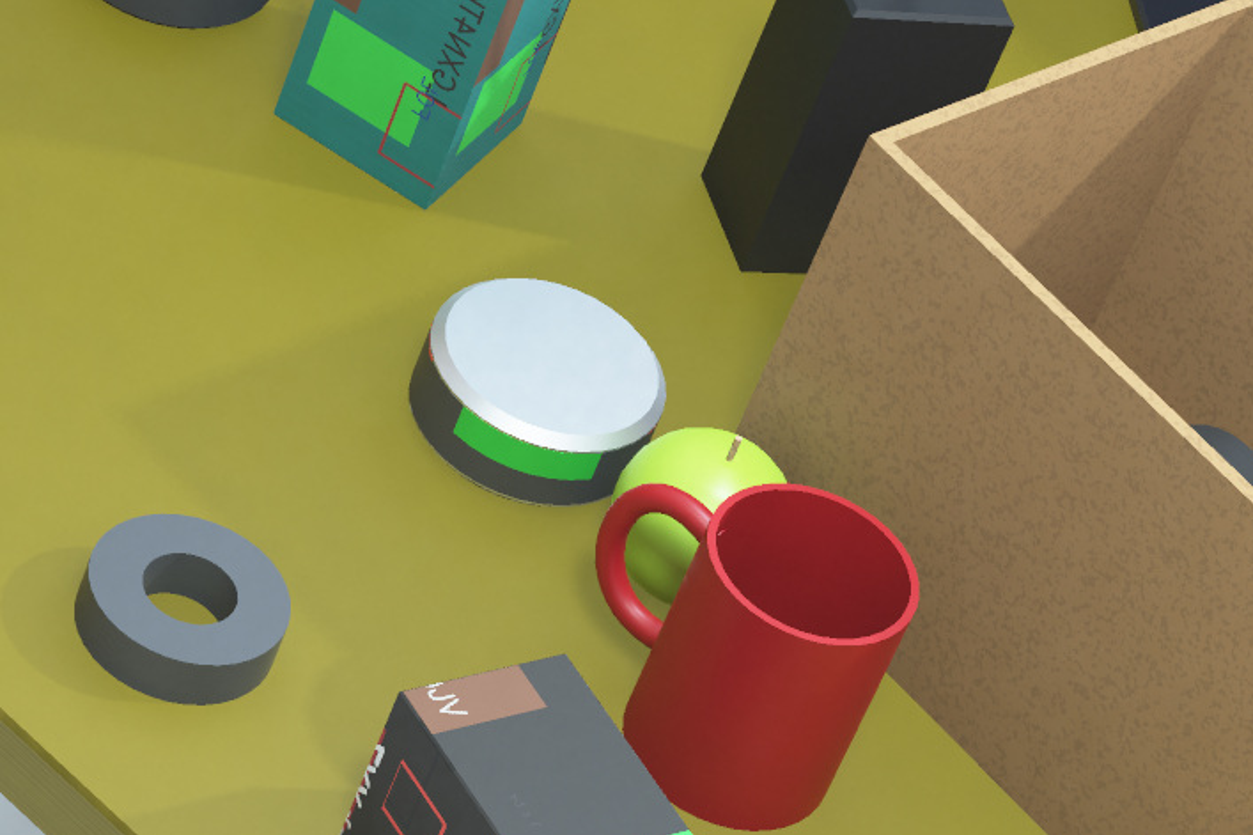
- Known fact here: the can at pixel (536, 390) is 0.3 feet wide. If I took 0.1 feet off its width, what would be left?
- It works out to 0.2 feet.
